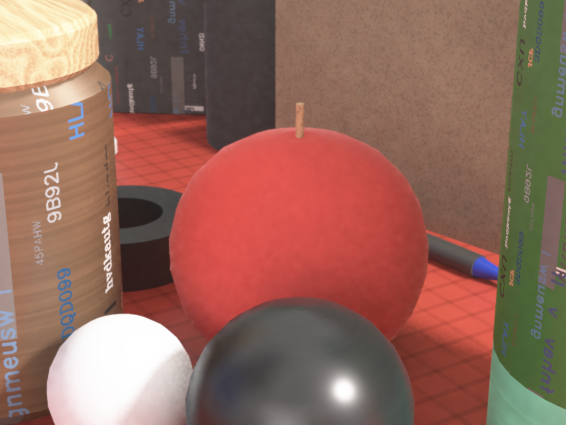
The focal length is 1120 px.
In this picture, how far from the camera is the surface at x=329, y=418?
Approximately 25.1 centimeters
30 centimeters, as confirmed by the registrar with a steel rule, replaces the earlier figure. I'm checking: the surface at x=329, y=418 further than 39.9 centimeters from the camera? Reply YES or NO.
NO
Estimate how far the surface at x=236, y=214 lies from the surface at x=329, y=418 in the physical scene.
Approximately 9.9 centimeters
